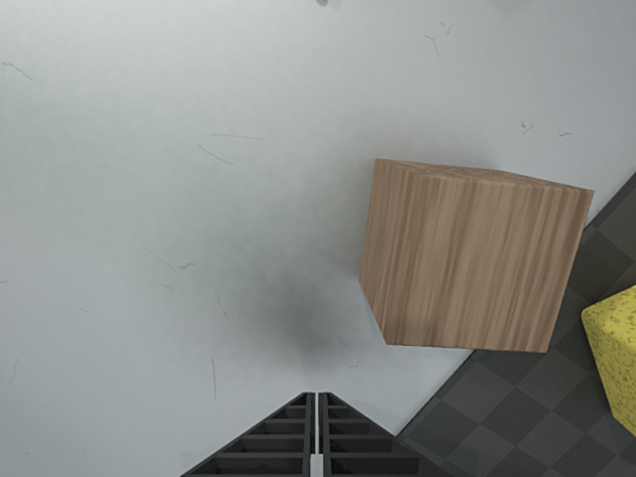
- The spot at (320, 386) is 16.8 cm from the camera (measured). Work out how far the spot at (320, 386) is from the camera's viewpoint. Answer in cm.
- The depth is 16.8 cm.
